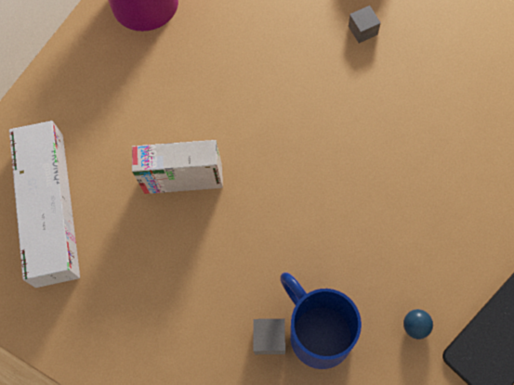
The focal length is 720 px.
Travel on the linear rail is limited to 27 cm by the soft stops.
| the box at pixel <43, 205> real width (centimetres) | 5.5 |
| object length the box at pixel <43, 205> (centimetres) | 17.9 |
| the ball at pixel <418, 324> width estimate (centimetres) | 2.9 |
